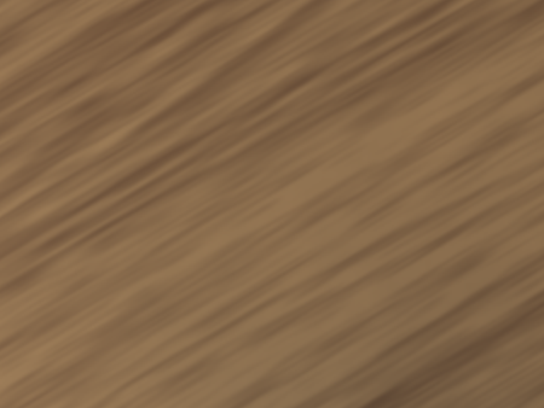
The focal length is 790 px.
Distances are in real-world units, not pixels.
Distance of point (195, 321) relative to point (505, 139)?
10.1 cm
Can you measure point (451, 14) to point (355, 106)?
3.8 cm
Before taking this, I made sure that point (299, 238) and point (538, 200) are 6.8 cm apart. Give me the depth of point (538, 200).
22.1 cm
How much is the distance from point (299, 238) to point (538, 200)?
6.8 cm
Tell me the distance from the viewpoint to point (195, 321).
22.5 cm
